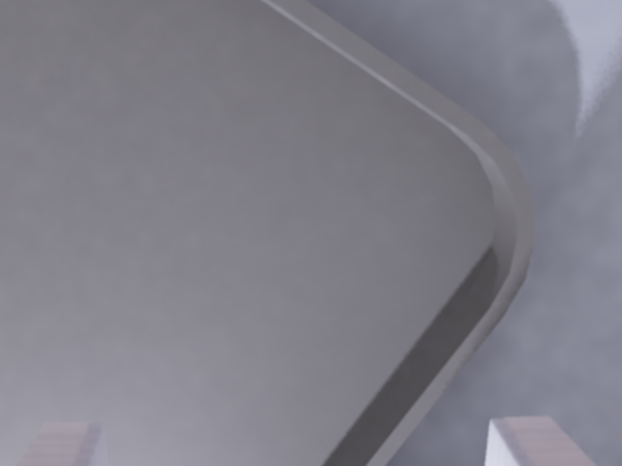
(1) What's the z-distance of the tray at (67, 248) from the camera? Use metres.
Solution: 0.186 meters
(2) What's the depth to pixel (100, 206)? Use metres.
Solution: 0.184 meters
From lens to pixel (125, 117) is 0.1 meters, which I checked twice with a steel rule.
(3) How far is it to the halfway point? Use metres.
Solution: 0.05 meters
